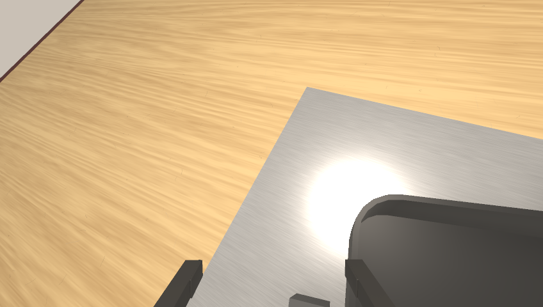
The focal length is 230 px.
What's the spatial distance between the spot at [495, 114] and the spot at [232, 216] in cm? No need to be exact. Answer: 33 centimetres
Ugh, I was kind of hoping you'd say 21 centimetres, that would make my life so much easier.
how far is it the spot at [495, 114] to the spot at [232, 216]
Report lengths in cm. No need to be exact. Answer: 33 centimetres
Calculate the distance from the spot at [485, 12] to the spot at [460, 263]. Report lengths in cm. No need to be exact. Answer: 35 centimetres
